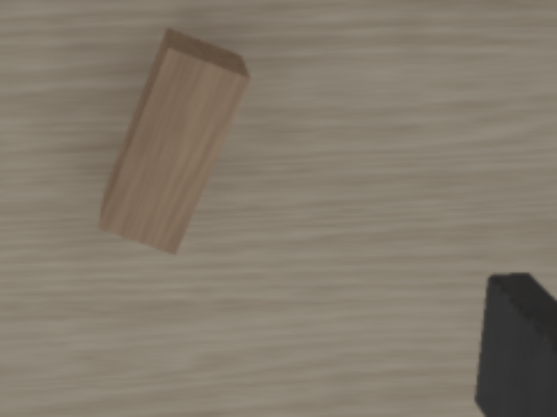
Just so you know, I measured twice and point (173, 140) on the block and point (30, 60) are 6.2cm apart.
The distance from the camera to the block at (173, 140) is 27cm.
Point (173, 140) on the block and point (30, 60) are 6.2cm apart.
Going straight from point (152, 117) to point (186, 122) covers 1.1cm.
